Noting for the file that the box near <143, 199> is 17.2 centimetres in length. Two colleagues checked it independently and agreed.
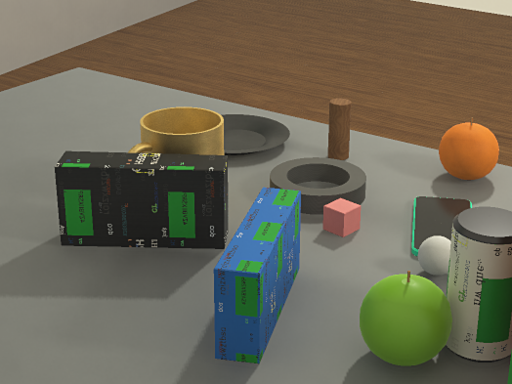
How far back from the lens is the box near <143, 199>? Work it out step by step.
Real size = 17.2 cm, as given
Edge pixels: (57, 198), (227, 201)
Apparent size = √((227 - 57)² + (201 - 198)²) = 170 px
Focal length ≈ 910 px
Depth = focal length · real size / apparent size = 910 · 17.2 / 170 = 92.1 cm
